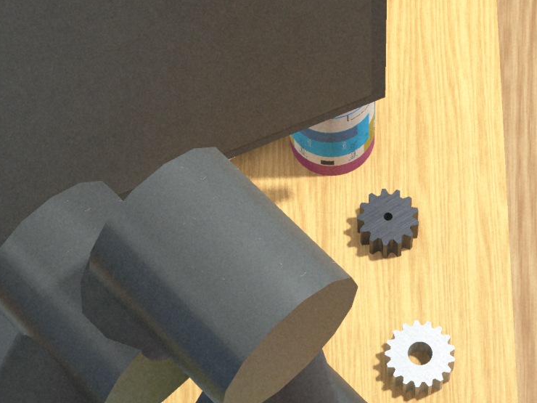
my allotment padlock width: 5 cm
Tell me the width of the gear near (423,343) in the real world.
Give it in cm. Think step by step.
Depth ≈ 100.6 cm
Opposite edges: (384, 358), (454, 358)
Apparent span = 454 - 384 = 70 px
Focal length ≈ 1670 px
True span = depth · apparent span / focal length = 100.6 · 70 / 1670 = 4.2 cm
